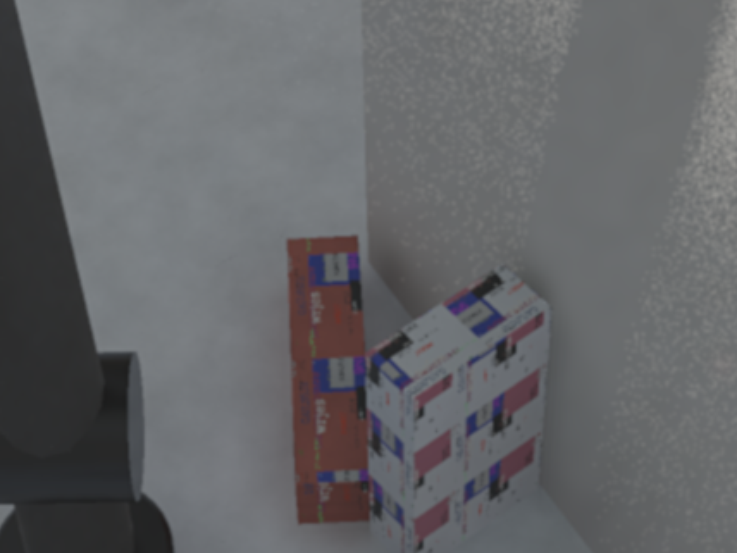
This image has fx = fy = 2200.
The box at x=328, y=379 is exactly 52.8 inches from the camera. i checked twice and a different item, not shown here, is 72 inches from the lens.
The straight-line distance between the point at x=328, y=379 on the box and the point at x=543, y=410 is 5.6 inches.
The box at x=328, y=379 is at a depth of 52.8 inches.
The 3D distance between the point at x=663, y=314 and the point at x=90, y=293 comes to 19 inches.
